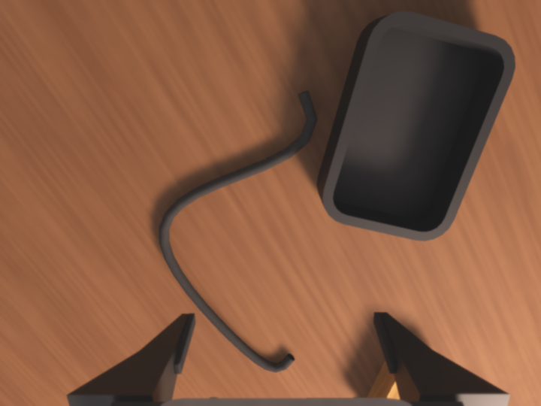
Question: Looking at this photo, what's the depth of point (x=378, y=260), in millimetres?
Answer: 252

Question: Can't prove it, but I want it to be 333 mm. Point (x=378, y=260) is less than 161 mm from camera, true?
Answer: no

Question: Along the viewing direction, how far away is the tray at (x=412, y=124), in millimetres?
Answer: 223

